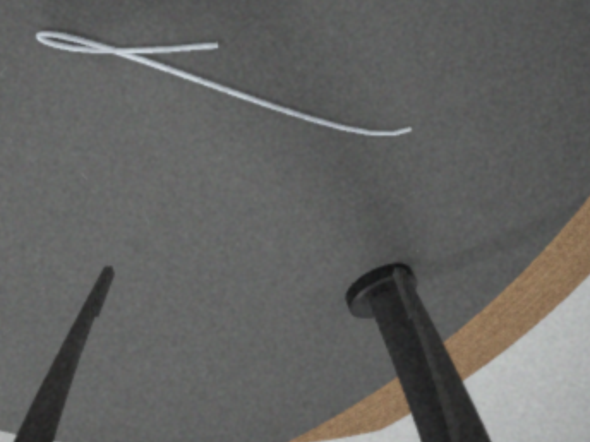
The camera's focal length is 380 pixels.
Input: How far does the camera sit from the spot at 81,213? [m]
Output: 0.272 meters
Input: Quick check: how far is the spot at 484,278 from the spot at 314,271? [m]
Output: 0.317 meters
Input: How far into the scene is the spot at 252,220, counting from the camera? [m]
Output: 0.323 meters
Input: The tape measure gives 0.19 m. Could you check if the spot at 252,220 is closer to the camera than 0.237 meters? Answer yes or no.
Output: yes
